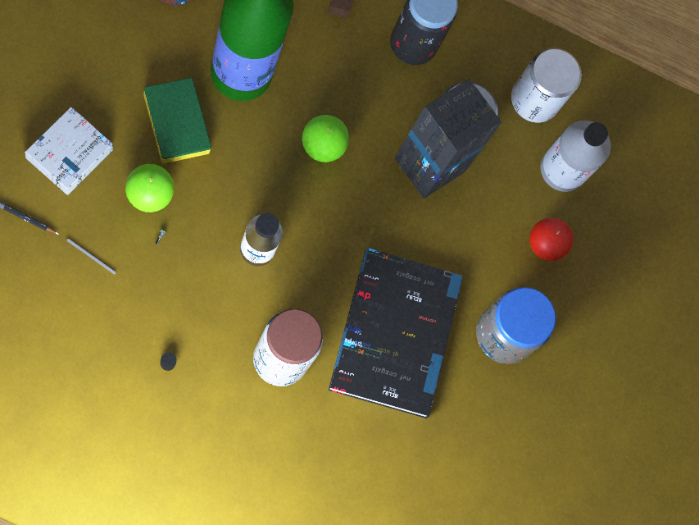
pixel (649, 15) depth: 325 centimetres
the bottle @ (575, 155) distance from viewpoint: 215 centimetres
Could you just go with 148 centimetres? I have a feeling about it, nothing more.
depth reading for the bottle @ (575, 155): 215 centimetres
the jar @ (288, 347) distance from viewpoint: 198 centimetres
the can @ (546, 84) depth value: 218 centimetres
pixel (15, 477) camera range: 203 centimetres
